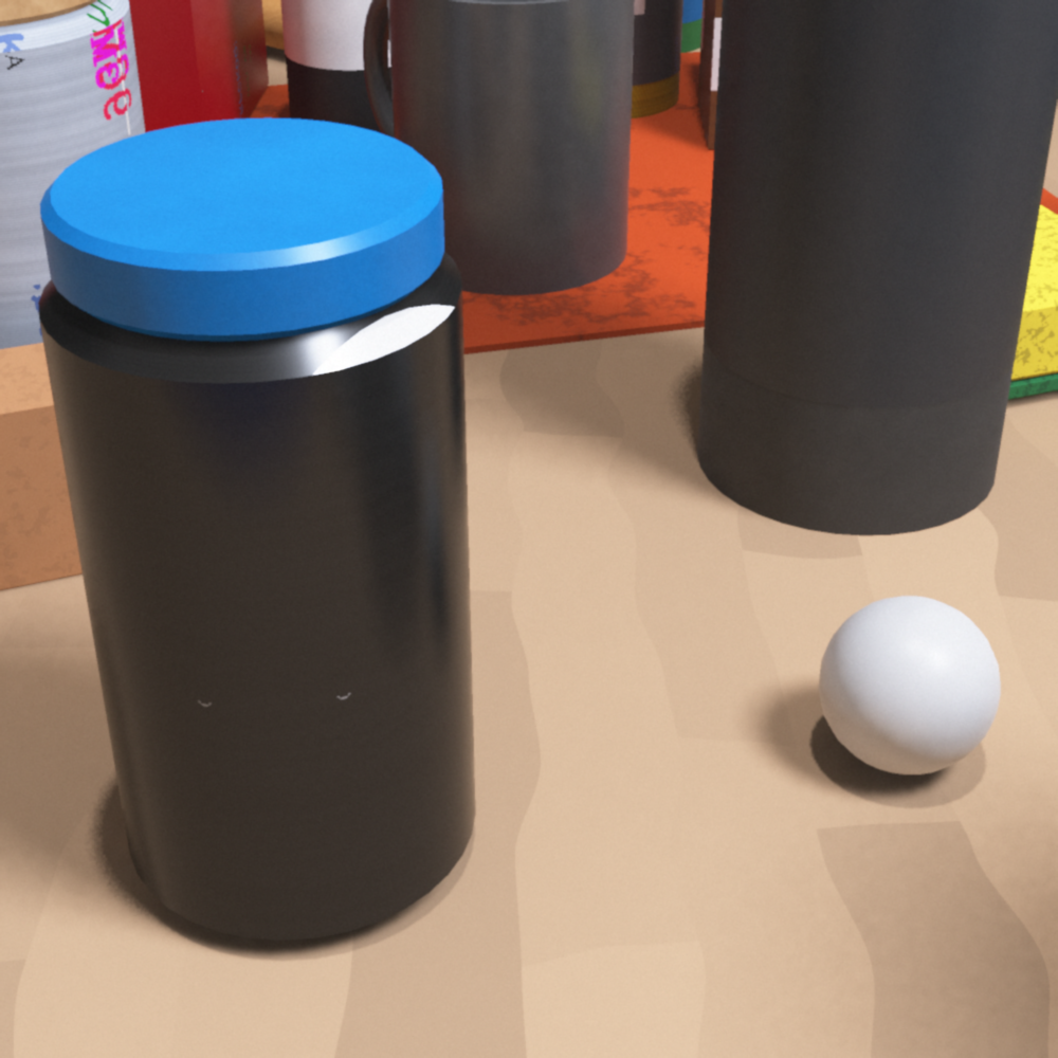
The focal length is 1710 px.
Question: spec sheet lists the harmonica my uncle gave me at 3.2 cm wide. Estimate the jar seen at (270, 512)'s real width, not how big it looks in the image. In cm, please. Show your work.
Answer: Depth ~ 31.4 cm
Opposite edges: (80, 559), (466, 495)
Span in the image = sqrt((466 - 80)**2 + (559 - 495)**2) = 391 px
Actual span = depth * span in the image / focal length = 31.4 * 391 / 1710 = 7.2 cm
